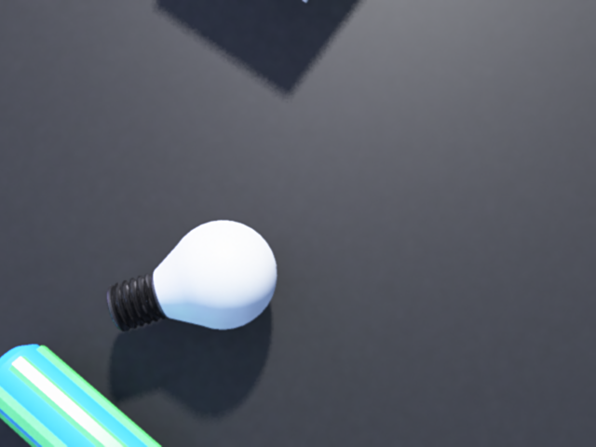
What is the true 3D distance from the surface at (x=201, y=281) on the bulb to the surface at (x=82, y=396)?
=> Around 0.05 meters.
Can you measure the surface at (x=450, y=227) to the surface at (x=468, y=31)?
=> Around 0.062 meters.
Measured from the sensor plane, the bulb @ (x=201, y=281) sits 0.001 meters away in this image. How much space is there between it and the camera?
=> 0.001 meters can't be right. It looks like about 0.148 meters.
